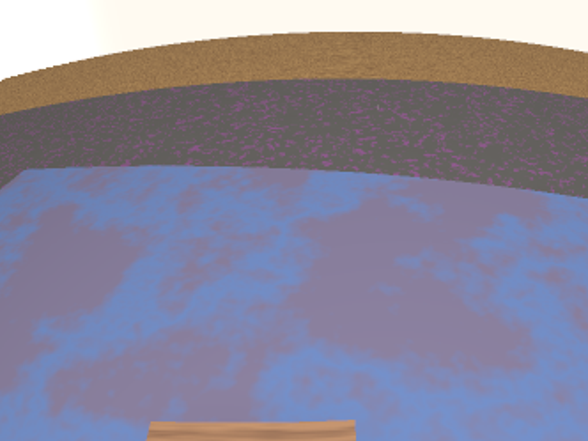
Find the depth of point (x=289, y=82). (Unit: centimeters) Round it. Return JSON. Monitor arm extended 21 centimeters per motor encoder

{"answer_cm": 69}

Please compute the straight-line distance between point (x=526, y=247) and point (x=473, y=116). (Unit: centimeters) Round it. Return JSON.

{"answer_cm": 28}

